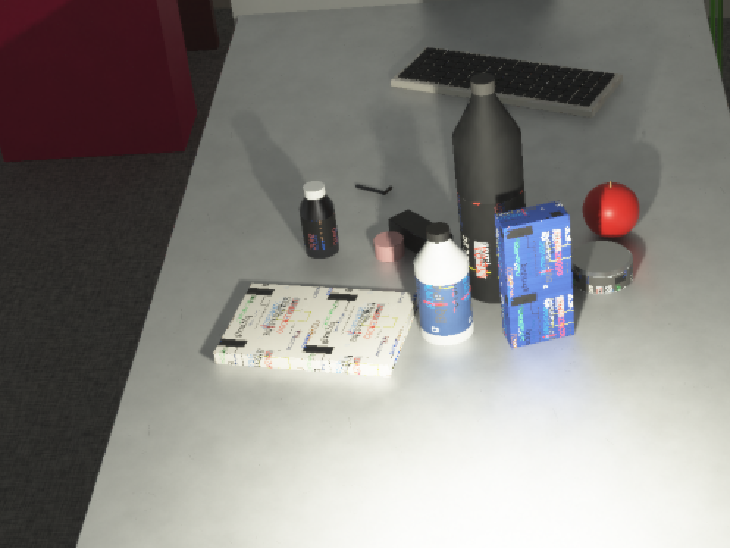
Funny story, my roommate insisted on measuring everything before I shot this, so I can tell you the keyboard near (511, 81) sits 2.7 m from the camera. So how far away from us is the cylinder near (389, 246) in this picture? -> 2.31 m
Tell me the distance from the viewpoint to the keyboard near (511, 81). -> 2.7 m
